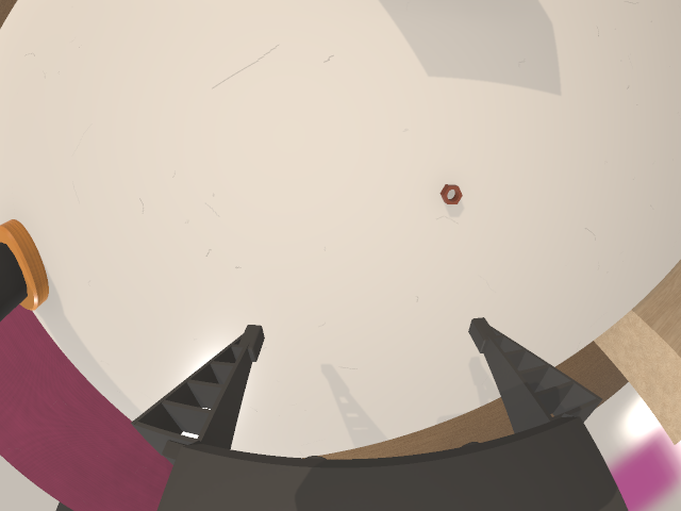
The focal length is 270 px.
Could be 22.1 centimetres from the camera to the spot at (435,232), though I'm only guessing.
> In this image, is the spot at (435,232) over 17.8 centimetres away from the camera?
no
